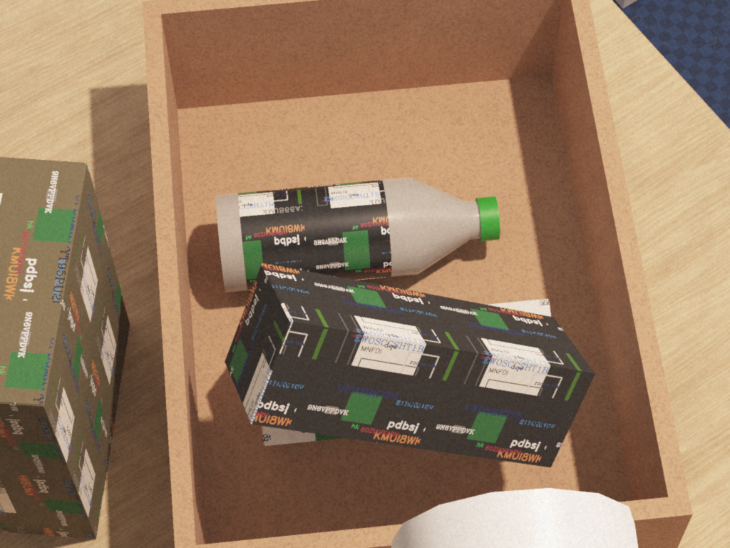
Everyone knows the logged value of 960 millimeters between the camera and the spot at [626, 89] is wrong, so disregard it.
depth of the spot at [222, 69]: 1281 millimeters
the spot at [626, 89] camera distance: 1330 millimeters
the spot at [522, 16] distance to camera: 1263 millimeters
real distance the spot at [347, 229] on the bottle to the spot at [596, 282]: 174 millimeters
